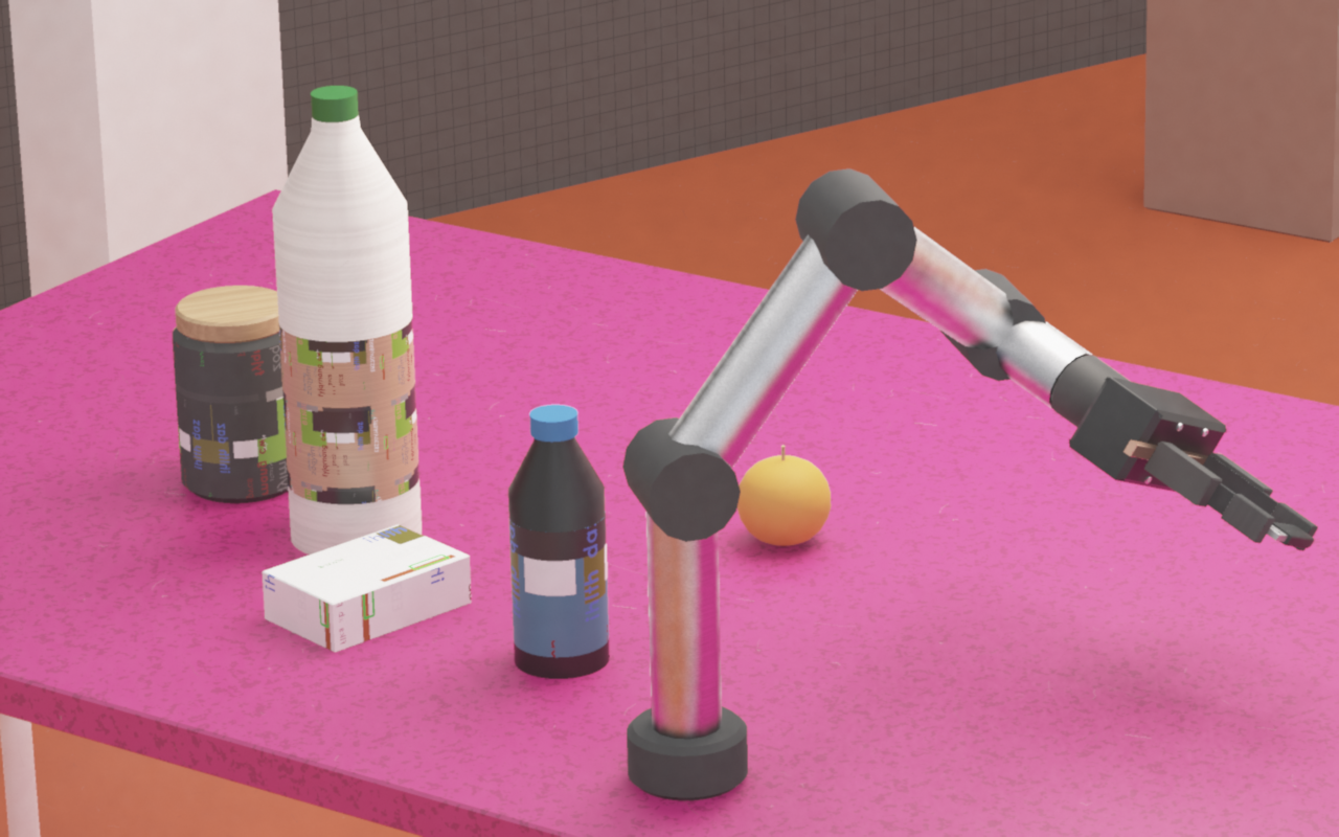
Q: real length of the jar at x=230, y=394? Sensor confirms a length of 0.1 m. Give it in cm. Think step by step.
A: Actual span = 10.0 cm (your figure)
So the length is 10.0 cm.
